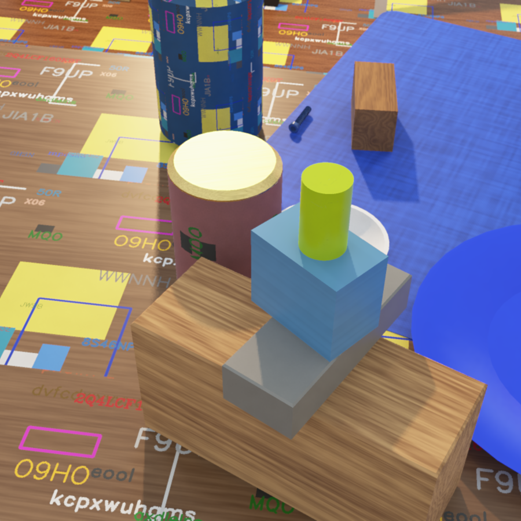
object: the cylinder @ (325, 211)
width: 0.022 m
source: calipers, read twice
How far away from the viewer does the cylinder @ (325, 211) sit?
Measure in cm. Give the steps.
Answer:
Physical span ≈ 2.2 cm (given)
Edges: (300, 210), (350, 212)
Span in pixels = √((350 - 300)² + (212 - 210)²) = 50 px
Focal length ≈ 830 px
Distance = focal length · physical span / span in pixels = 830 · 2.2 / 50 = 36.5 cm
